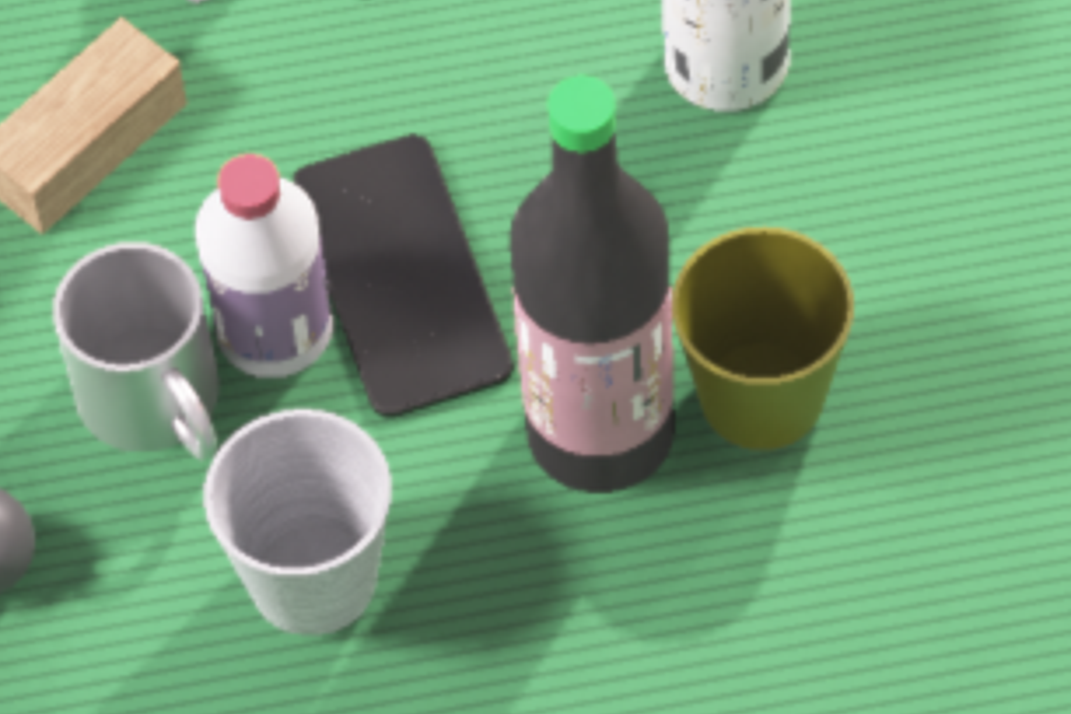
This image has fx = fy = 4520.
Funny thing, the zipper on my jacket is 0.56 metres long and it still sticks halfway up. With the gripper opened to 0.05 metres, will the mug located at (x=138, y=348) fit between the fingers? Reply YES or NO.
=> NO
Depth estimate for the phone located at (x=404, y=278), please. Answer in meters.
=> It's roughly 2.34 metres from the lens.
